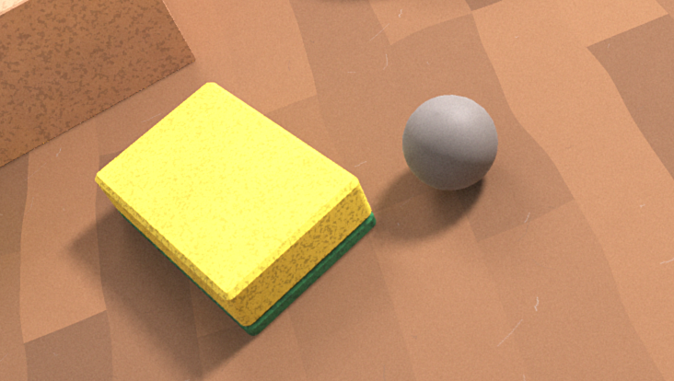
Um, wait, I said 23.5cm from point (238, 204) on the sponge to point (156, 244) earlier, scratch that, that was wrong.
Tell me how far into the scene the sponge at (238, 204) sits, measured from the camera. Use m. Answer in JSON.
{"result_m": 0.364}
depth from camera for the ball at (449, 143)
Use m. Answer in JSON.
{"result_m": 0.346}
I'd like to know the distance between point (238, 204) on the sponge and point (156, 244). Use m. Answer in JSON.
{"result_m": 0.044}
